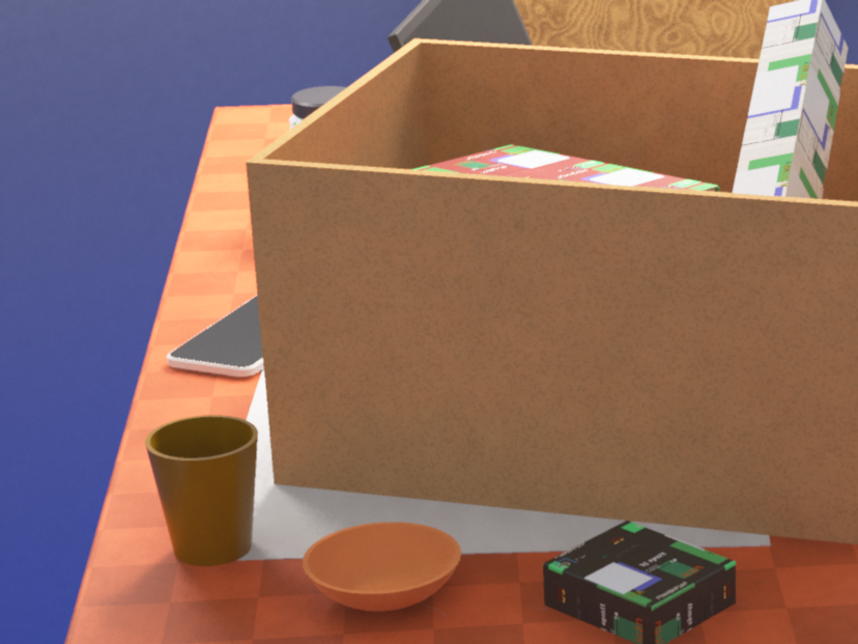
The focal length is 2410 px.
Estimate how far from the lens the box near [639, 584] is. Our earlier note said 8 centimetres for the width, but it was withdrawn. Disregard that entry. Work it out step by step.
Actual size ~ 9.8 cm
Opposite edges: (560, 555), (715, 613)
Size in pixels = sqrt((715 - 560)**2 + (613 - 555)**2) = 165 px
Distance = focal length * actual size / size in pixels = 2410 * 9.8 / 165 = 143.1 cm
